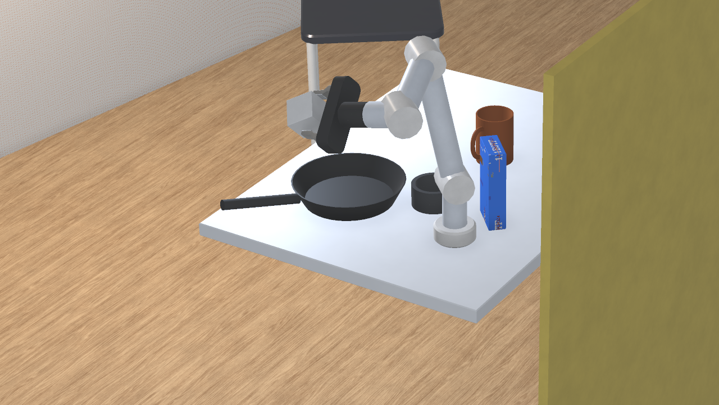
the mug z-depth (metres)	4.04
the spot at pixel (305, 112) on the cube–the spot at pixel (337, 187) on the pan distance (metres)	0.45
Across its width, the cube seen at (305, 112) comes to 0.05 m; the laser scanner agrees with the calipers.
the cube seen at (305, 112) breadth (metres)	0.05
